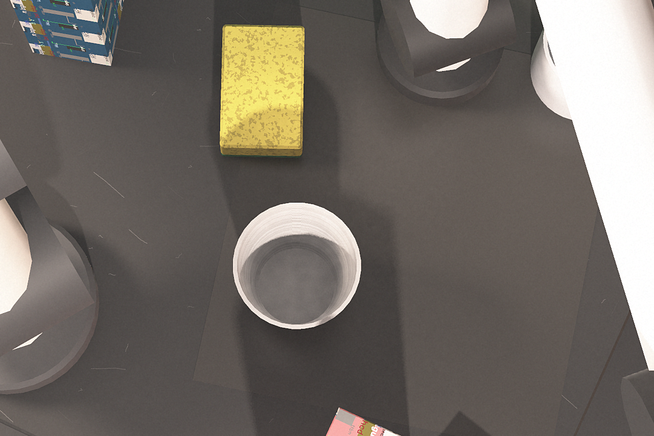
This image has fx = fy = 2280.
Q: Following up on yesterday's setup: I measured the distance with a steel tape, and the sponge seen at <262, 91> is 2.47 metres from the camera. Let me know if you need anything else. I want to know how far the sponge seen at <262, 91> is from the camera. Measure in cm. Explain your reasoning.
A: Distance ≈ 247.0 cm (your figure)
No estimate is needed, so the answer is 247.0 cm.
